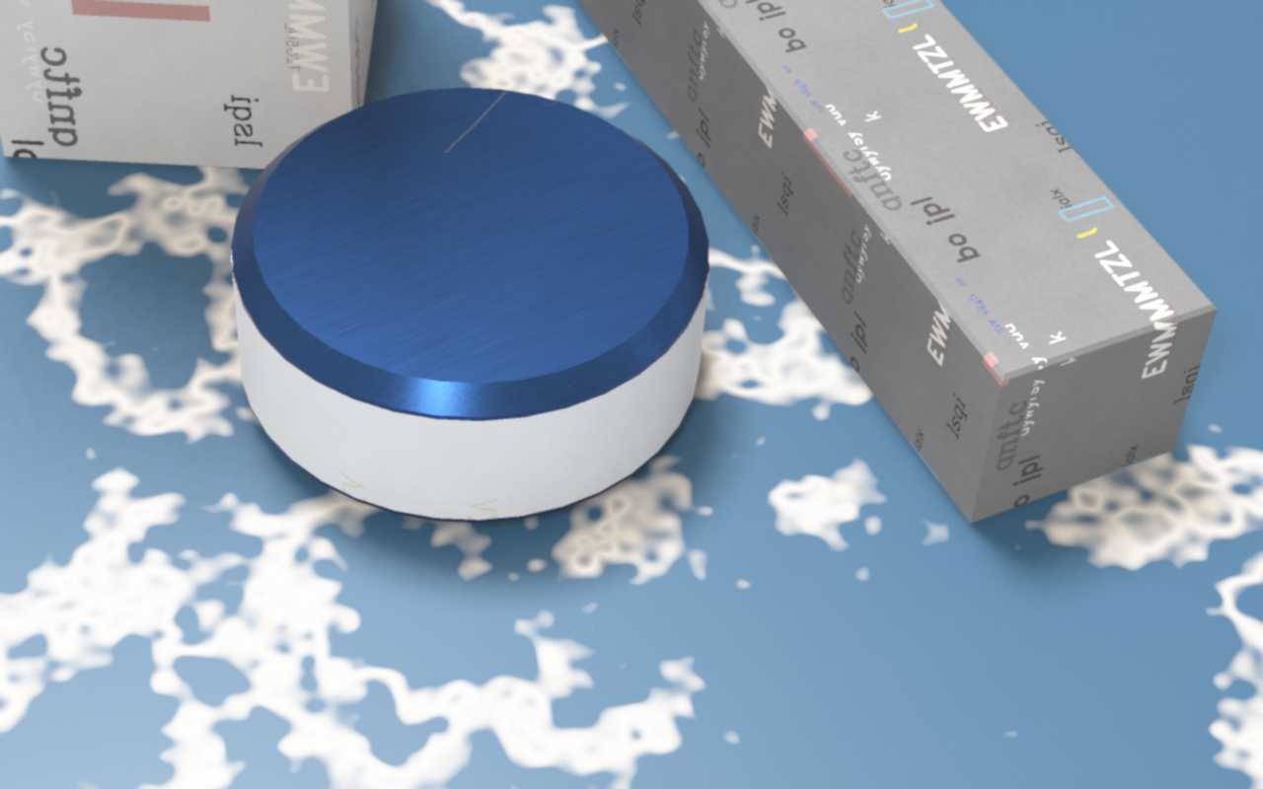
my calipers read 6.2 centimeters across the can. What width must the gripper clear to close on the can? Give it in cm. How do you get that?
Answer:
Actual span = 6.2 cm, as given
No estimate is needed, so the answer is 6.2 cm.
